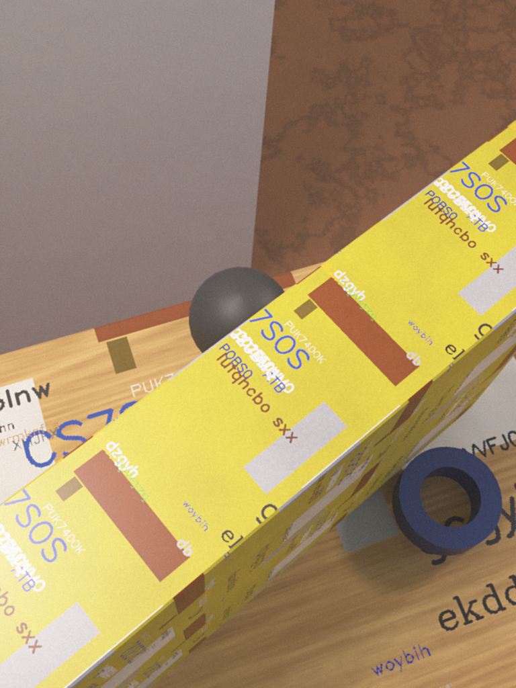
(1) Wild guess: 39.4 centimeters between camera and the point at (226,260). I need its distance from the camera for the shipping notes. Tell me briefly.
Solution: The point at (226,260) sits about 117 centimeters away.
